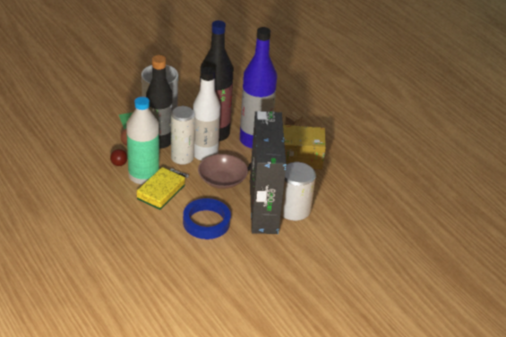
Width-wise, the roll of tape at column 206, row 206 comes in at 10 centimetres.
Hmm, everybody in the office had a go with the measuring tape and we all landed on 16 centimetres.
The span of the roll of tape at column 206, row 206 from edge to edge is 16 centimetres.
